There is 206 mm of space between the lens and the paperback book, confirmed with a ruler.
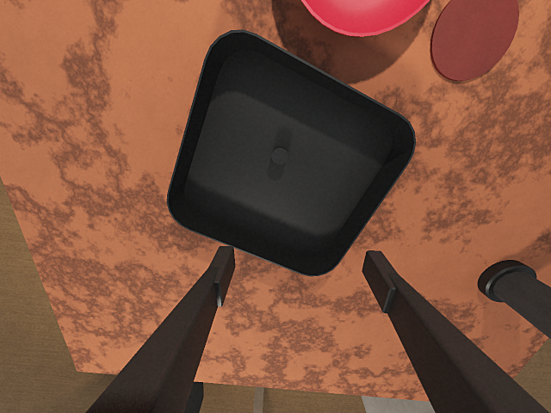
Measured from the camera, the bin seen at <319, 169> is 326 mm away.
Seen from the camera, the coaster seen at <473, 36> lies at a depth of 260 mm.
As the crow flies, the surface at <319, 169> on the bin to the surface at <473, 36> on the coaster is 254 mm.
